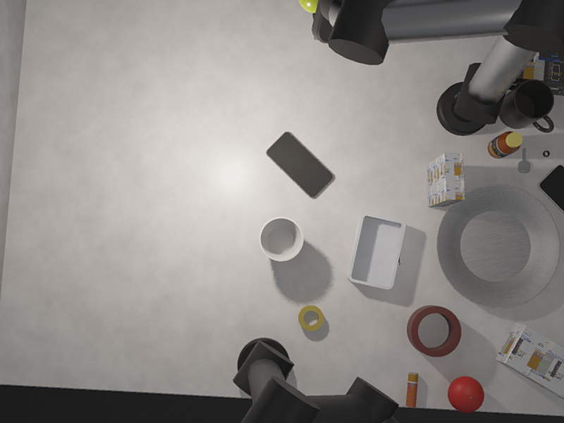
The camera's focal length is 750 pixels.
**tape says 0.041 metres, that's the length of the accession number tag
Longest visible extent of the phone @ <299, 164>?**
approx. 0.15 metres

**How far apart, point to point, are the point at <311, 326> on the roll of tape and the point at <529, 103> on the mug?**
approx. 0.68 metres

